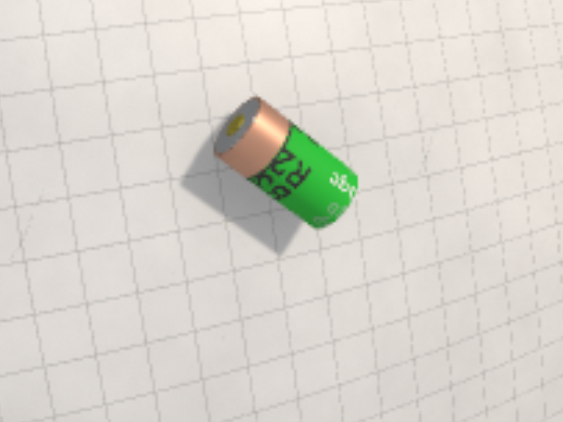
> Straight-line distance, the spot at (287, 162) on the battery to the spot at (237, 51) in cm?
6.3 cm.
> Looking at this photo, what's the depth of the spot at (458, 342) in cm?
44.8 cm.
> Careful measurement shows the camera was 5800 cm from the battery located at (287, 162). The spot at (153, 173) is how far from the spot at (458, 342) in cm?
20.1 cm.
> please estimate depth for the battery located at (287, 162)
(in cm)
I think there's been a mix-up: it looks like 35.6 cm, not 5800 cm.
